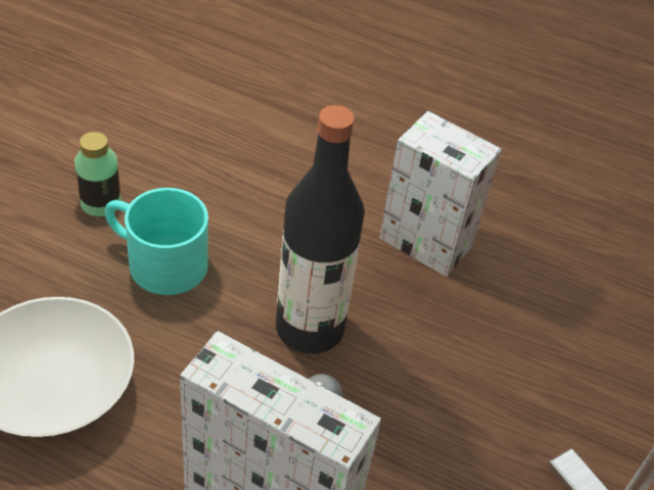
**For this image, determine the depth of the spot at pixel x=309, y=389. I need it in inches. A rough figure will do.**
Roughly 31 inches.

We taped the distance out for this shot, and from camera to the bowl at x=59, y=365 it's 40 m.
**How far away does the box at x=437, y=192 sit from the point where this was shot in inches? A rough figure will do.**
Looks like 42 inches.

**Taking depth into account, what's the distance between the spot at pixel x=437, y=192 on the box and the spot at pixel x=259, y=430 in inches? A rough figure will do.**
They're about 16 inches apart.

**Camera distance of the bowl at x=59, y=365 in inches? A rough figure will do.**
Roughly 40 inches. The 40 m figure must have the wrong number or unit.

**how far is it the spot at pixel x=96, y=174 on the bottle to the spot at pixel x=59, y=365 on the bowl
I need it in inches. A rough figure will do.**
roughly 9 inches

